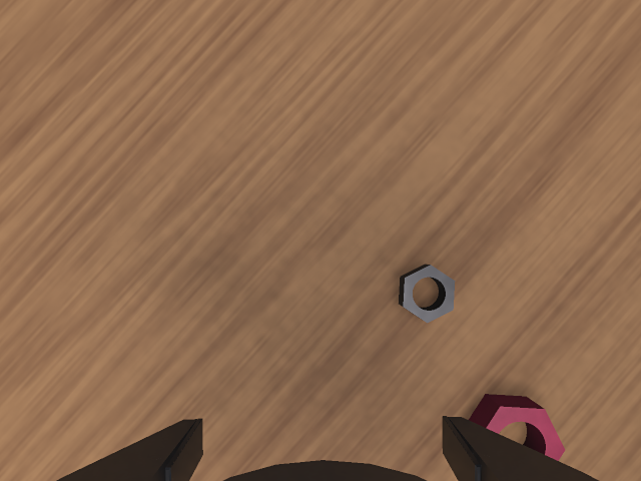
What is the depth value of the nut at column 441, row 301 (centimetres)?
24 centimetres
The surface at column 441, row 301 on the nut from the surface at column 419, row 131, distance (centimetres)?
9.1 centimetres
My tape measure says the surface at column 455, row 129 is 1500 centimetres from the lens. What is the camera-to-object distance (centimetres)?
About 25.1 centimetres, going by the photo. Is 1500 centimetres a typo?
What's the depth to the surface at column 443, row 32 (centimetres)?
25.2 centimetres
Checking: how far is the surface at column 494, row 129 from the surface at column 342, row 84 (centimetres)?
8.6 centimetres
